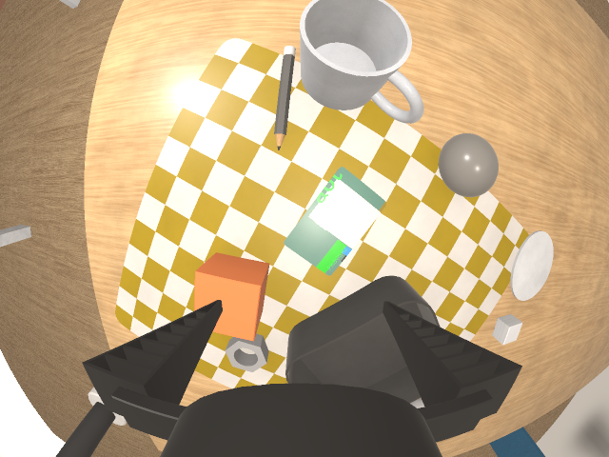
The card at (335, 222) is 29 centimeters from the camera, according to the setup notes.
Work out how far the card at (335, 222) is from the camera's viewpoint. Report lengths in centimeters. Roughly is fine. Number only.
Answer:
29
